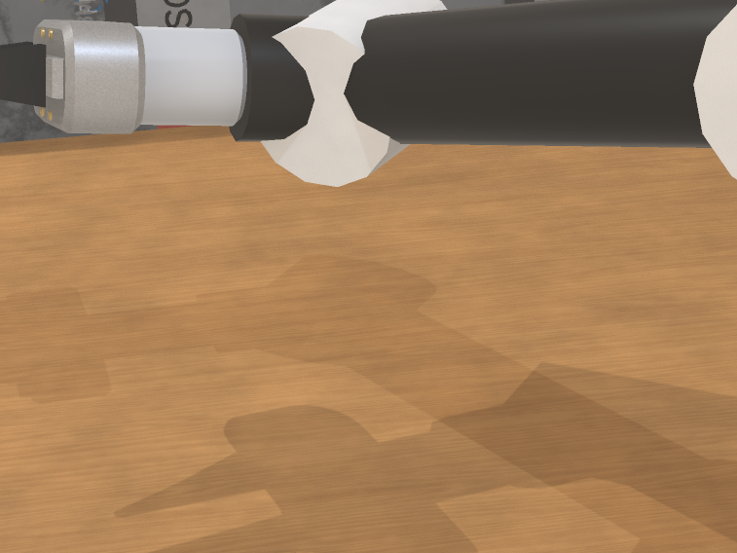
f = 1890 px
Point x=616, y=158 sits 145.8 centimeters from the camera.
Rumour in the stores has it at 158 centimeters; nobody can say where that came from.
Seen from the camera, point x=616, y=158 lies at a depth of 145.8 centimeters.
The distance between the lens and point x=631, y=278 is 125.4 centimeters.
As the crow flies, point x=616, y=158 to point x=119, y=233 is 38.7 centimeters.
